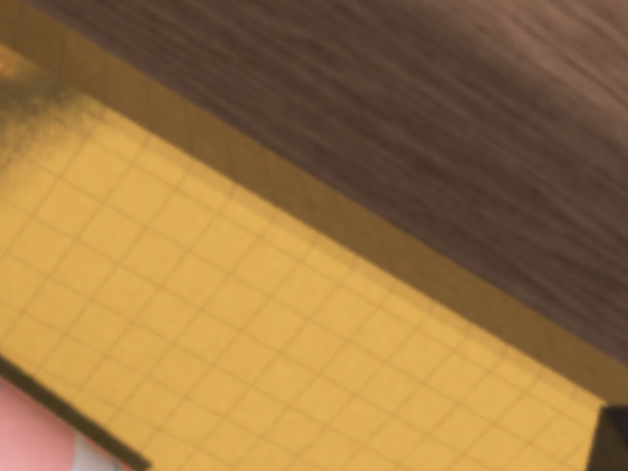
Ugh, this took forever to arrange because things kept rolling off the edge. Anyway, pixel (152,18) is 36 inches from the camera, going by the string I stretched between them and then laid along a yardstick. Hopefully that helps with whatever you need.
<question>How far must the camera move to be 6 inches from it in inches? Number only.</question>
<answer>30</answer>
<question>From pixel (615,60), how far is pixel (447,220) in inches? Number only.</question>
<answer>7.3</answer>
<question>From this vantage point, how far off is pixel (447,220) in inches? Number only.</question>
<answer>41.3</answer>
